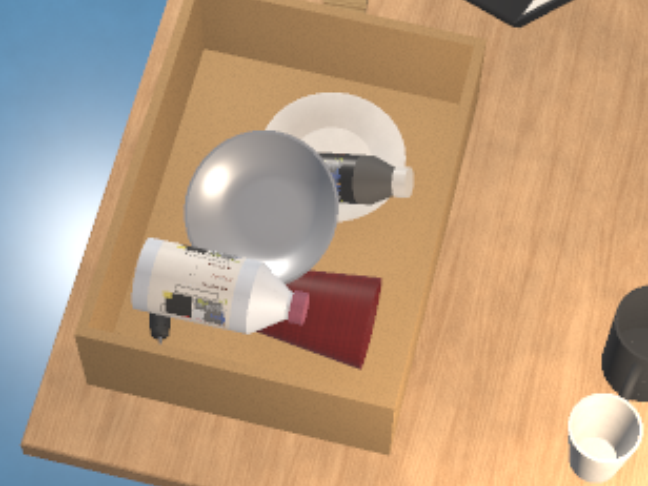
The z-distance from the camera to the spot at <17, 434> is 9.7 ft.
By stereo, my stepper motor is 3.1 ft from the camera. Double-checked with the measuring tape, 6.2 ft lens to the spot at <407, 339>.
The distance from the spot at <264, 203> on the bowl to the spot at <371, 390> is 0.7 ft.
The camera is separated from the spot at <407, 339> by 6.2 ft.
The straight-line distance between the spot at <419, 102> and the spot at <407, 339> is 1.1 ft.
